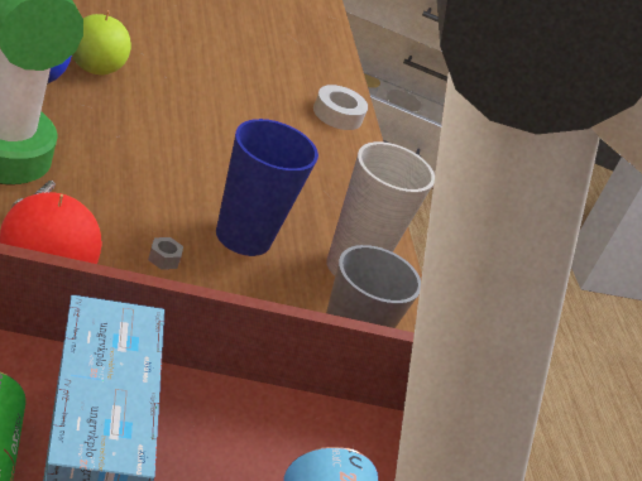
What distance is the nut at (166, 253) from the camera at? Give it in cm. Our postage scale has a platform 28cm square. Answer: About 110.4cm.
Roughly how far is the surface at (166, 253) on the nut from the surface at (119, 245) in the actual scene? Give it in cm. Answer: About 4cm.
